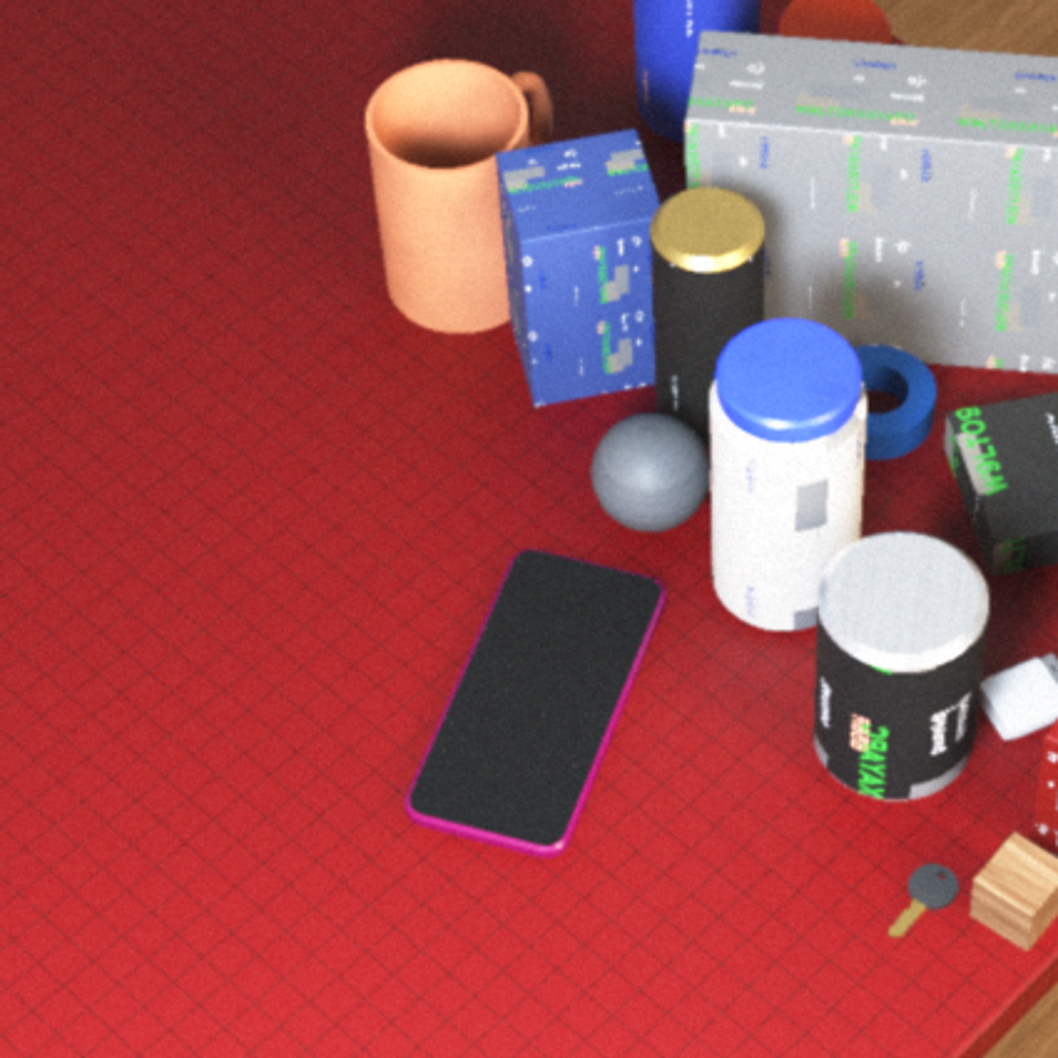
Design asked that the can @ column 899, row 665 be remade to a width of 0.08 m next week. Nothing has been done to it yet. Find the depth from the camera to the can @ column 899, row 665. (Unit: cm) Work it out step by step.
True size ≈ 7.1 cm
Edge pixels: (817, 664), (982, 669)
Size in the image = √((982 − 817)² + (669 − 664)²) = 165 px
Focal length ≈ 3120 px
Distance from the camera = focal length × true size ÷ size in the image = 3120 × 7.1 ÷ 165 = 134.3 cm
